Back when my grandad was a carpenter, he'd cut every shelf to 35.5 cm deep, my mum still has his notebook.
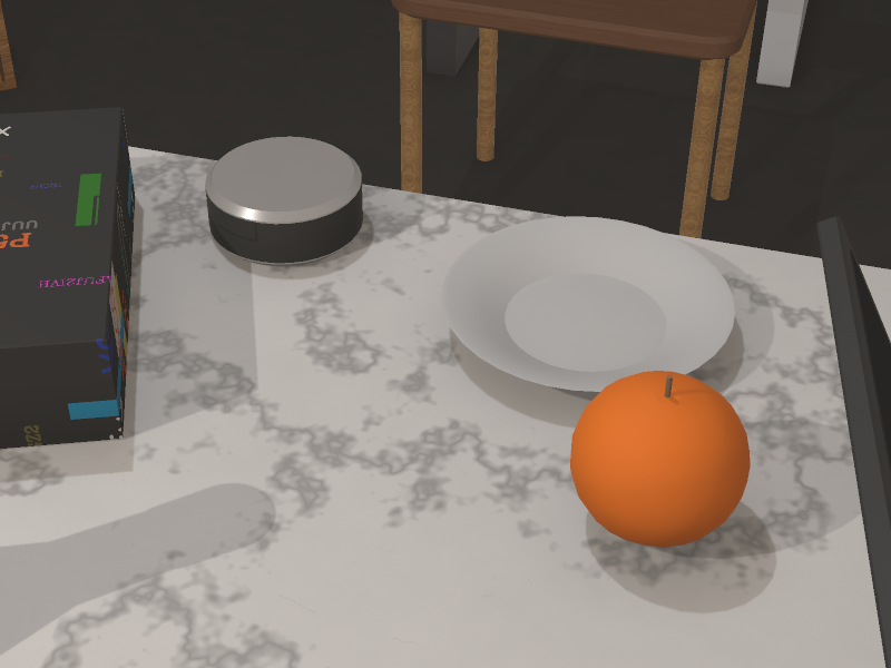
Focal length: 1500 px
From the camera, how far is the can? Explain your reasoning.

Real size ≈ 8.2 cm
Edge pixels: (207, 201), (361, 201)
Size in the image = 361 - 207 = 154 px
Distance from the camera = focal length * real size / size in the image = 1500 * 8.2 / 154 = 79.9 cm
